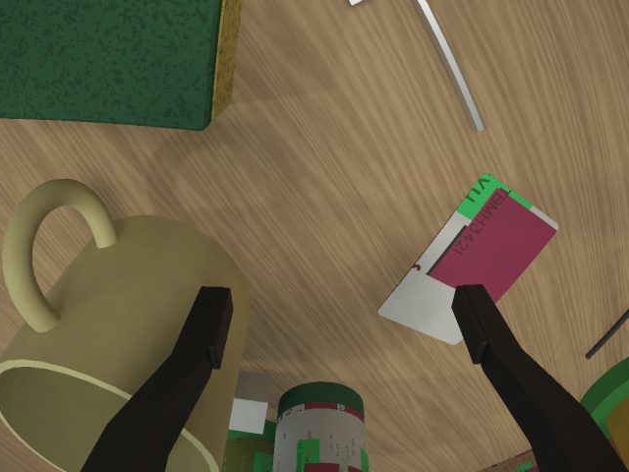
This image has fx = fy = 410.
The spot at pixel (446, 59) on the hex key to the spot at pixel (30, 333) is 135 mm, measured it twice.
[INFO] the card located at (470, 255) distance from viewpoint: 142 mm.
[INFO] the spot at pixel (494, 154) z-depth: 123 mm.
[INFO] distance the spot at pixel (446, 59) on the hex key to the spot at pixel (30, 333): 135 mm.
